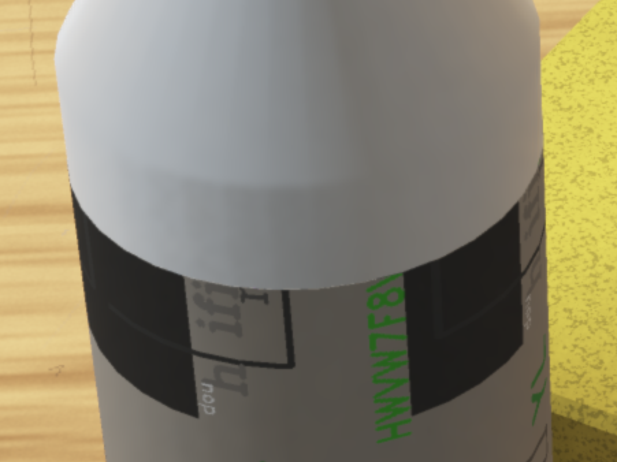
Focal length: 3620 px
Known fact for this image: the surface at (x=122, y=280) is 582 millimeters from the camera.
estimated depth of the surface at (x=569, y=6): 838 millimeters
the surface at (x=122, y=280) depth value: 582 millimeters
